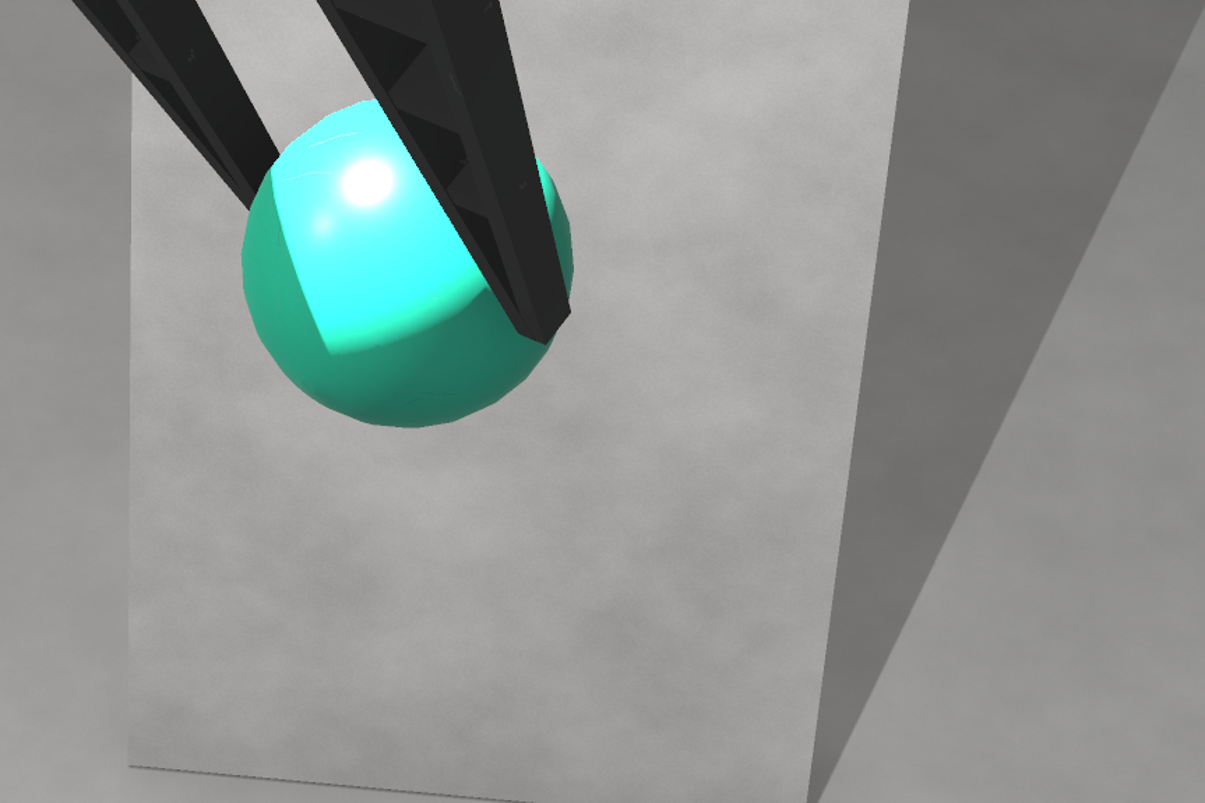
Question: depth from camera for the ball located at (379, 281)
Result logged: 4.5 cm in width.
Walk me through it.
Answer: Real size ≈ 4.5 cm (as stated)
Endpoints: (275, 164), (466, 415)
Apparent size = √((466 − 275)² + (415 − 164)²) = 315 px
Focal length ≈ 4800 px
Depth = focal length × real size / apparent size = 4800 × 4.5 / 315 = 68.6 cm
